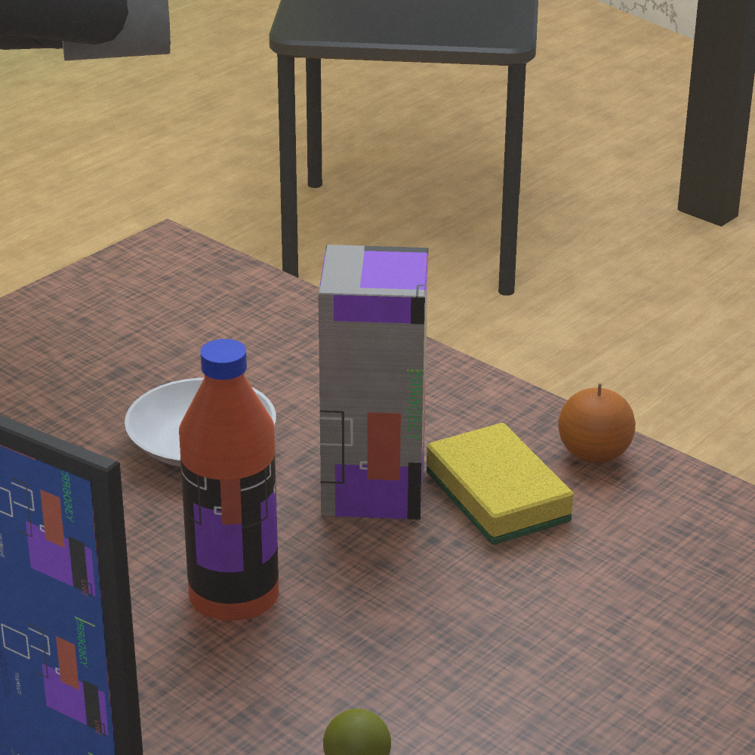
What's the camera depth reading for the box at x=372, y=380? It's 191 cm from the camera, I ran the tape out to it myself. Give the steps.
Depth ≈ 191.0 cm (as stated)
Answer: 191.0 cm
